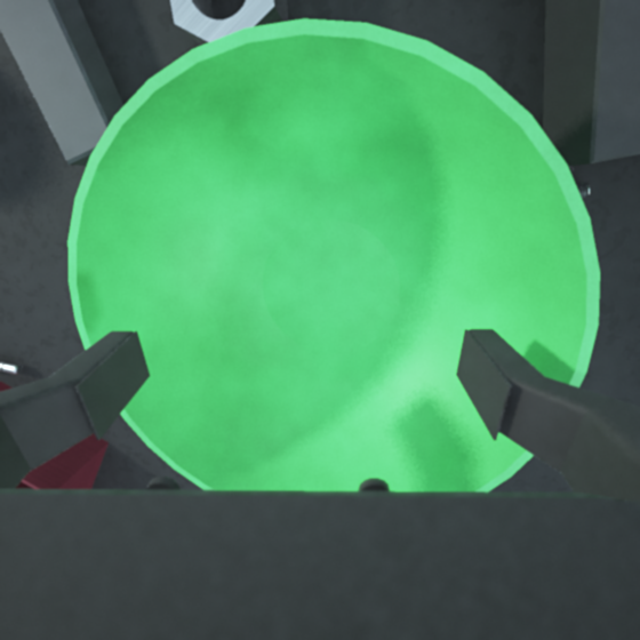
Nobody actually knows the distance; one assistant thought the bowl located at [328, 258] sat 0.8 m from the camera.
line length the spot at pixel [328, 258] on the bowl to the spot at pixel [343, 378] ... 0.06 m
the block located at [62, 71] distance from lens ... 0.14 m
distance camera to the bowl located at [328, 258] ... 0.16 m
